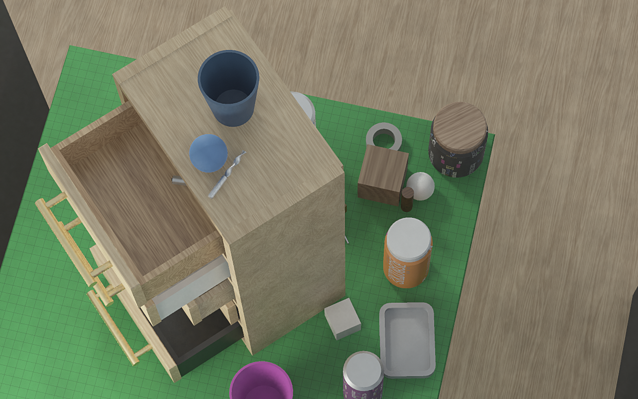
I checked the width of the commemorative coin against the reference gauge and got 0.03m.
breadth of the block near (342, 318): 0.04m
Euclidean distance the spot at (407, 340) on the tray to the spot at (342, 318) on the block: 0.1m
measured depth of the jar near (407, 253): 2.26m
